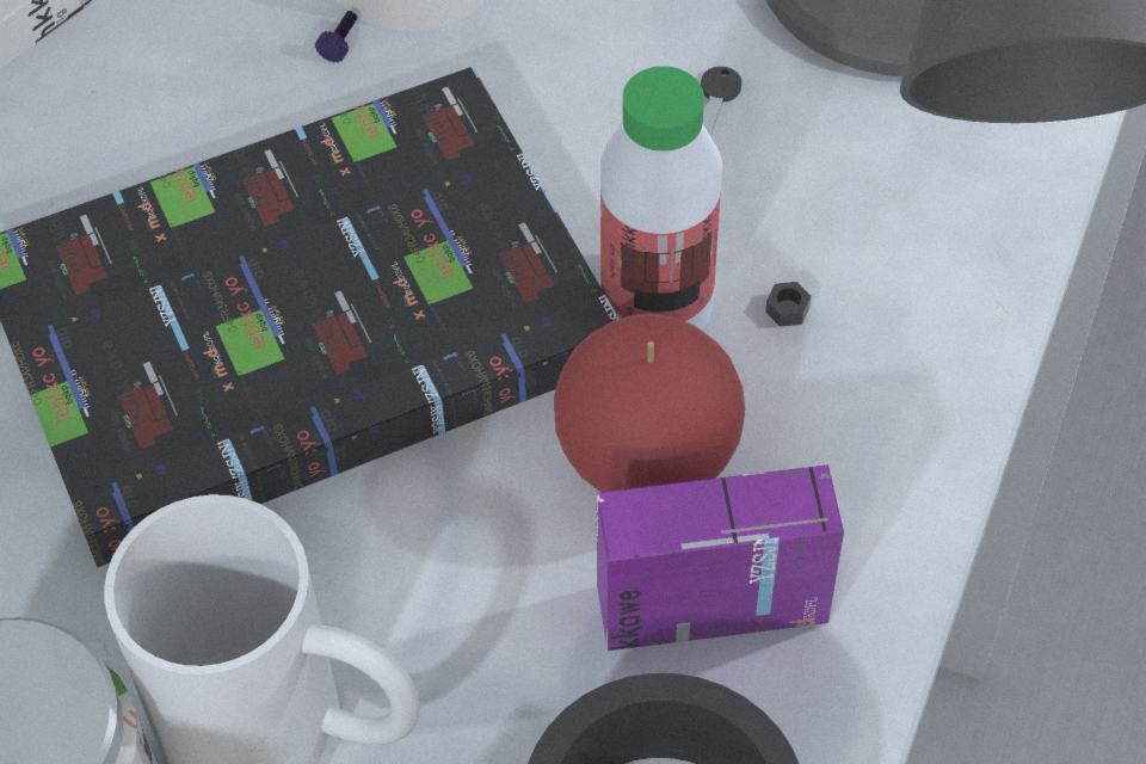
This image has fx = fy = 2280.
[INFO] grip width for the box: 8.8 cm
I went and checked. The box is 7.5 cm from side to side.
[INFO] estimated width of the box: 7.5 cm
